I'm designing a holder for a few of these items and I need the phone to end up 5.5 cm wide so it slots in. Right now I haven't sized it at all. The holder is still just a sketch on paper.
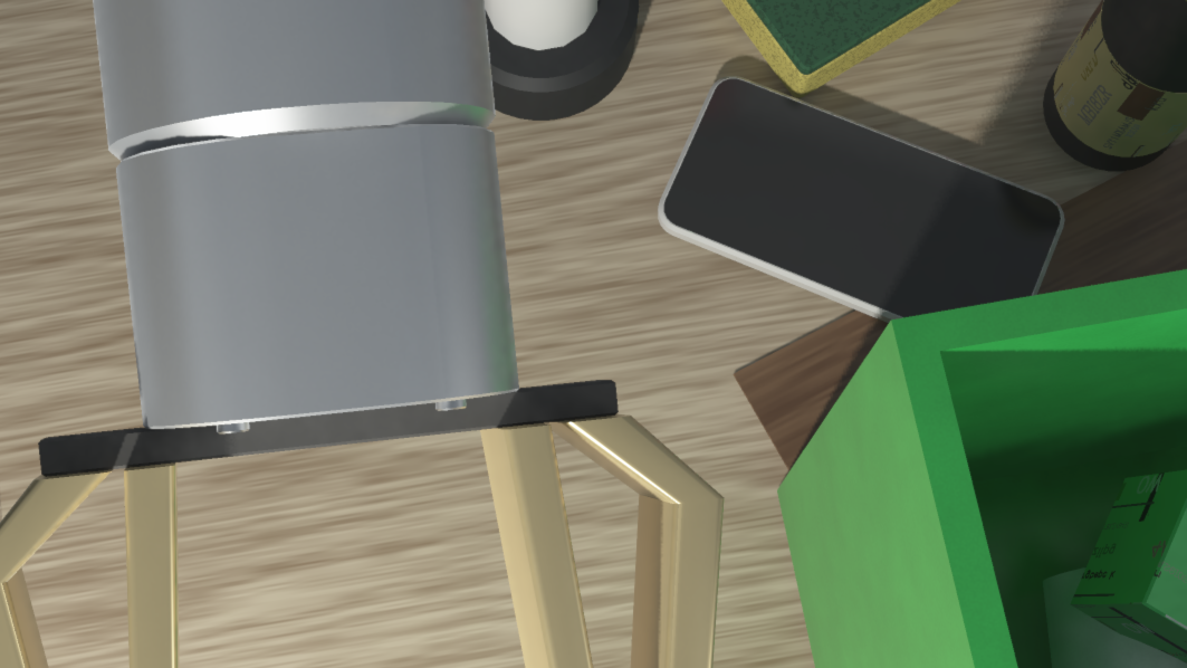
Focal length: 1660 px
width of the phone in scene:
7.2 cm.
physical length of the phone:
14.7 cm.
